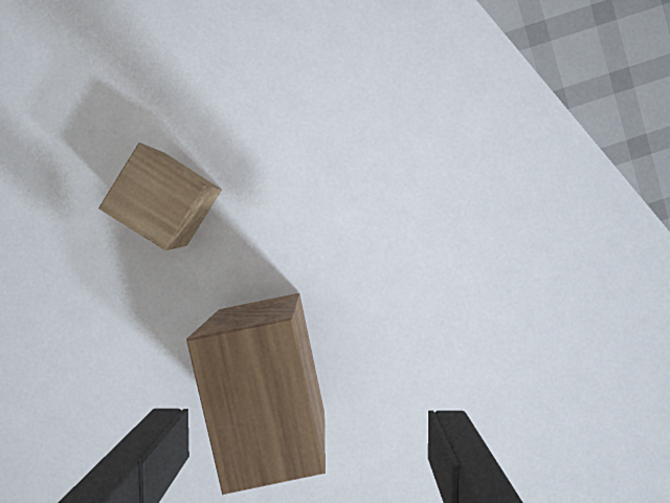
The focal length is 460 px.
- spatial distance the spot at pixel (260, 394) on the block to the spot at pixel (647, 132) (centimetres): 18.7
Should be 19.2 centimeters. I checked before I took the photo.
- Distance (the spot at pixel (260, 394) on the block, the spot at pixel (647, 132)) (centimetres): 19.2
